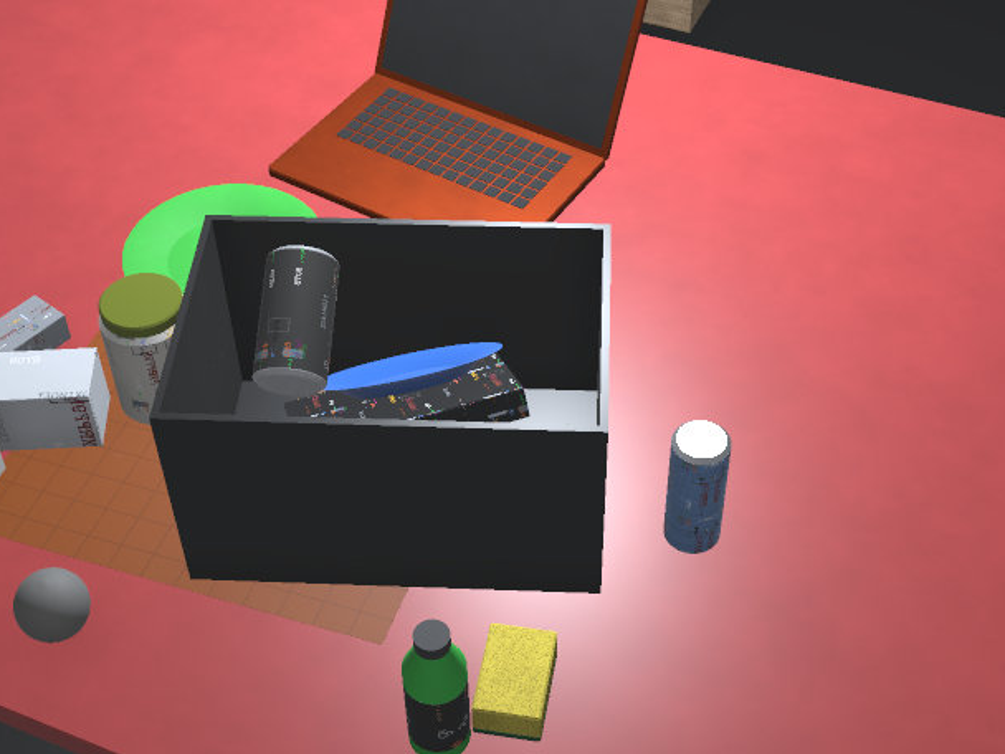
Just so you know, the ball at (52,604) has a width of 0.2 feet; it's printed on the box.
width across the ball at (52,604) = 0.2 feet.
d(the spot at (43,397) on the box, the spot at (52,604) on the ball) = 0.8 feet.
